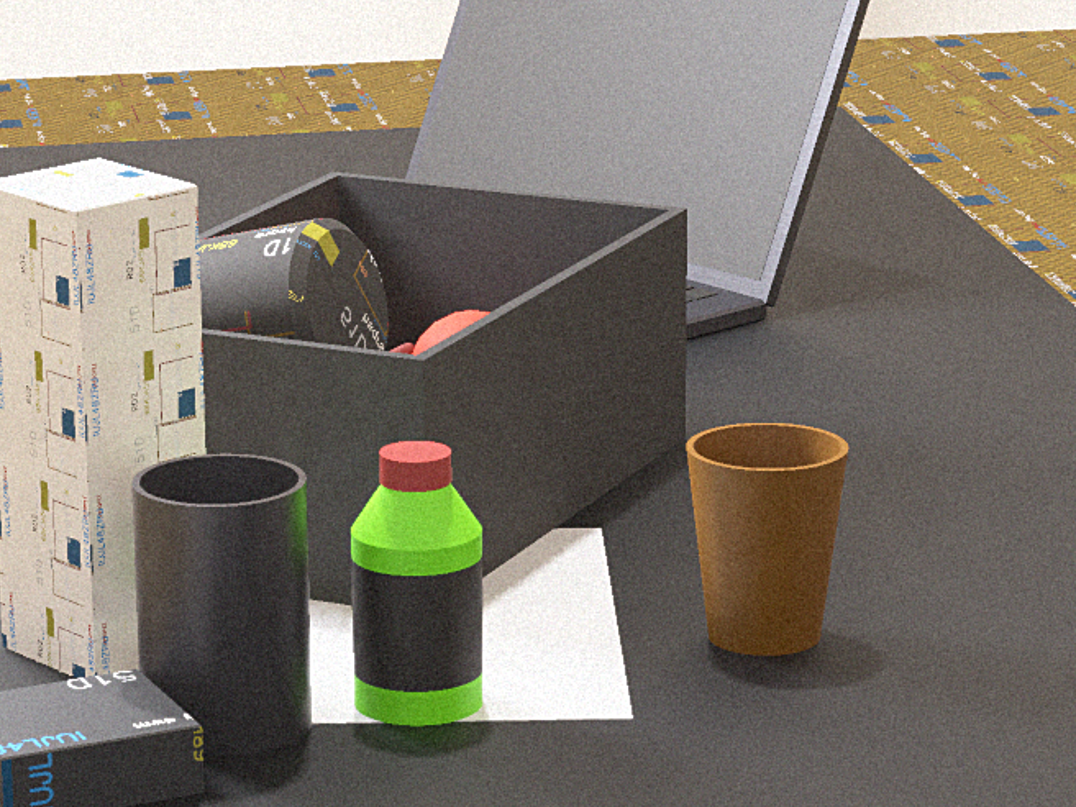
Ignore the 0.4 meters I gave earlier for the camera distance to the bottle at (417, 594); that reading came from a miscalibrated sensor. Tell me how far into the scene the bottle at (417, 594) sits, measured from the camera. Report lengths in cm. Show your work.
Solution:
Physical size ≈ 5.4 cm
Edge pixels: (351, 584), (481, 582)
Apparent size = √((481 − 351)² + (584 − 582)²) = 130 px
Focal length ≈ 4190 px
Distance from the camera = focal length × physical size / apparent size = 4190 × 5.4 / 130 = 174.0 cm
